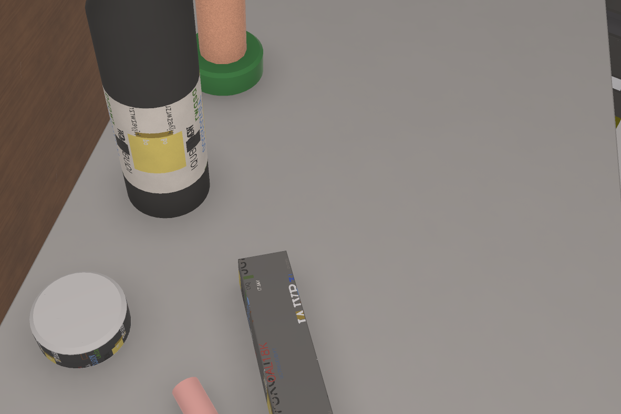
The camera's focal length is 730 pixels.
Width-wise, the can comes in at 8.3 cm.
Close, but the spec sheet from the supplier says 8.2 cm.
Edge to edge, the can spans 8.2 cm.
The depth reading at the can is 63.6 cm.
